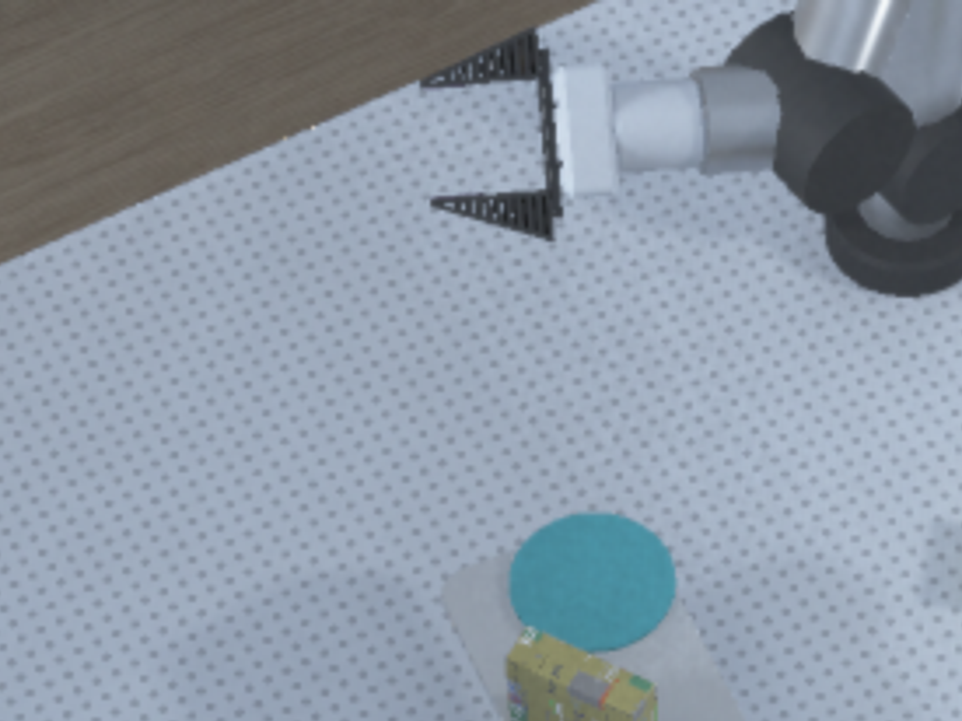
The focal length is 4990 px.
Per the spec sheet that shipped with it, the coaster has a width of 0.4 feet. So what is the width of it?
0.4 feet
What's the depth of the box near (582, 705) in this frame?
~11.8 feet
